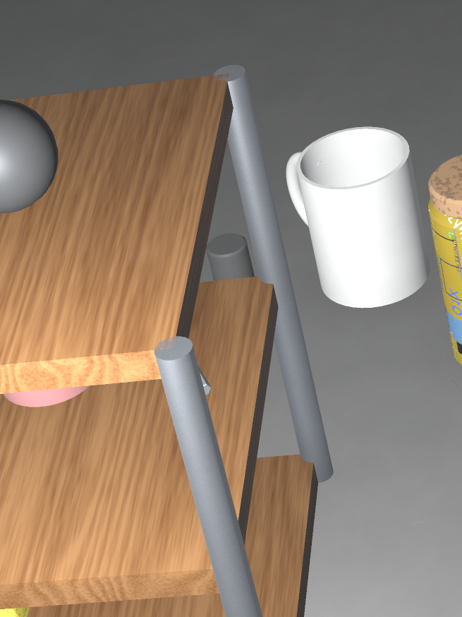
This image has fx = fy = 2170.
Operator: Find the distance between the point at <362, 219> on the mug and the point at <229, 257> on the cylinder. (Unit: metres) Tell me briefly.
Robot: 0.114 m
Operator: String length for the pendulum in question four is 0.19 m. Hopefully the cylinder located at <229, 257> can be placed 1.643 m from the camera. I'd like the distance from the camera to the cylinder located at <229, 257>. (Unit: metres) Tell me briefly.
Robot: Roughly 1.593 m from the viewpoint.
